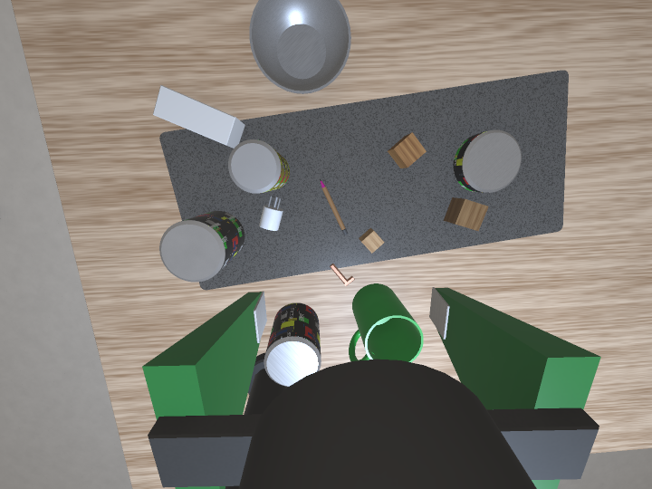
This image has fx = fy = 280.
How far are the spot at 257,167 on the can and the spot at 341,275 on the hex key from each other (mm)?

Approximately 228 millimeters.

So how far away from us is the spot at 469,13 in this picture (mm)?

It's roughly 381 millimeters from the lens.

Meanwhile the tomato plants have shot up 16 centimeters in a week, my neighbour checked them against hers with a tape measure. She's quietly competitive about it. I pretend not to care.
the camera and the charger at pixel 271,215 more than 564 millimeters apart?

No

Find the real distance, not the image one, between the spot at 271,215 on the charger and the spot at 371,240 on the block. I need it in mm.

approx 150 millimeters

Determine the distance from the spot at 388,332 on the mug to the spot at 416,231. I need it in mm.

Around 166 millimeters.

